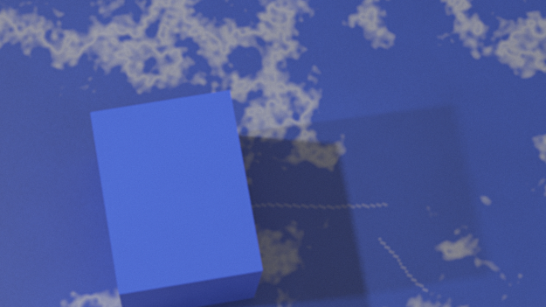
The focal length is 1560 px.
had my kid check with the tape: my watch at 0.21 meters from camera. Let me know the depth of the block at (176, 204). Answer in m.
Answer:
0.378
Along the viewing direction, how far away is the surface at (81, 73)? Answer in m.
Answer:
0.43
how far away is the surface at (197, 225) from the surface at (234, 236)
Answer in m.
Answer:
0.009
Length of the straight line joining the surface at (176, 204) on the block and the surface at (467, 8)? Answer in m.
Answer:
0.114
